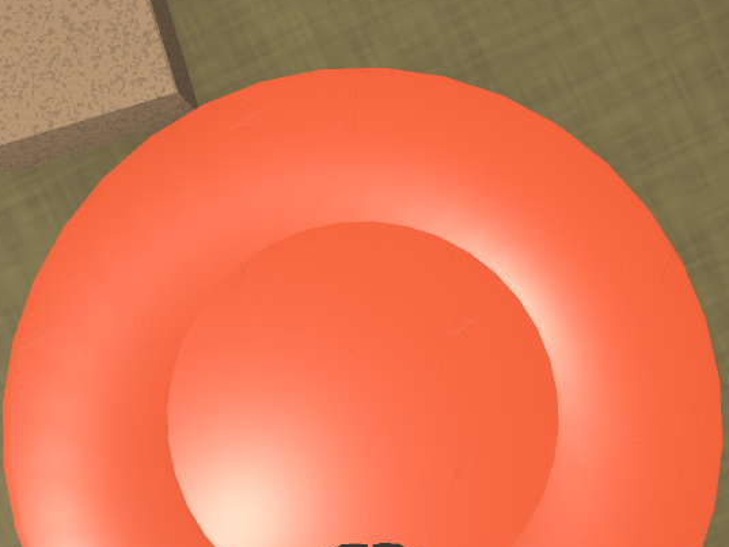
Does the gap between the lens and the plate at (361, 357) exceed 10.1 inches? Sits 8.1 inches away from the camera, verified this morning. No.
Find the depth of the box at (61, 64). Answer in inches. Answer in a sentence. That's 7.3 inches.
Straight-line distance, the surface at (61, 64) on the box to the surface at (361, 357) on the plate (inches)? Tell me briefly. Straight line: 5.4 inches.
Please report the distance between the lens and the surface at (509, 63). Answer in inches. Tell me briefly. 8.4 inches.
